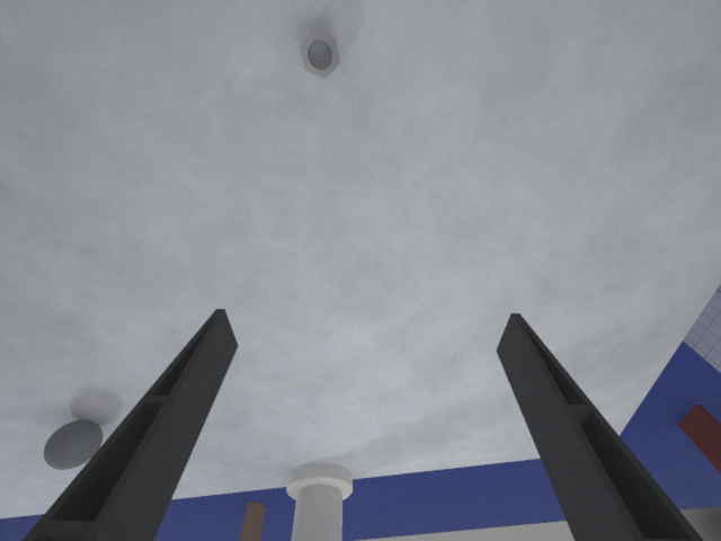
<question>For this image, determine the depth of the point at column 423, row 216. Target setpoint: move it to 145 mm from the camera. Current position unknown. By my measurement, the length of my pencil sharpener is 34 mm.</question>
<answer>~192 mm.</answer>
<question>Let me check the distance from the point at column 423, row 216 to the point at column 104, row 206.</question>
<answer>~195 mm.</answer>
